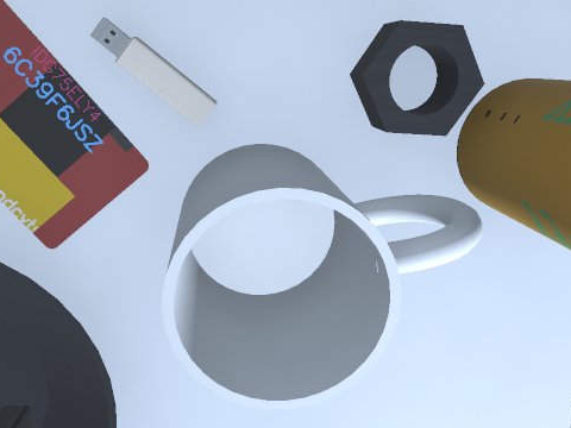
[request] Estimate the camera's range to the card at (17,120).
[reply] I'd say 20.9 centimeters.
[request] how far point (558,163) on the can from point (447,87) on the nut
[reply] roughly 6.2 centimeters
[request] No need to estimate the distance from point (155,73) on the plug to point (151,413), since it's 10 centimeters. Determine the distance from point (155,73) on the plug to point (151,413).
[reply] You said it's 10 centimeters.
